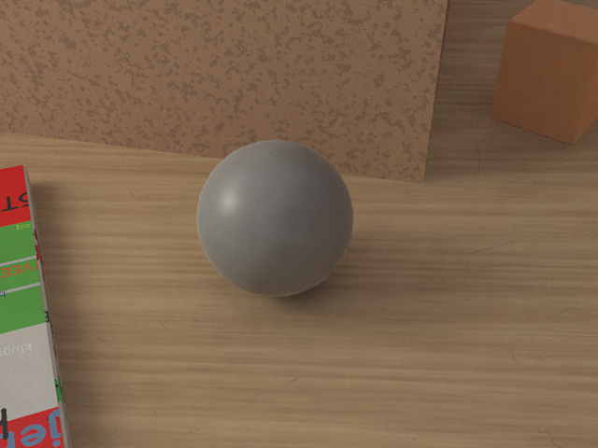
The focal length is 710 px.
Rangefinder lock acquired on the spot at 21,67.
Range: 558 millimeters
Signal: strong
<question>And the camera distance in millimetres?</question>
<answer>558 millimeters.</answer>
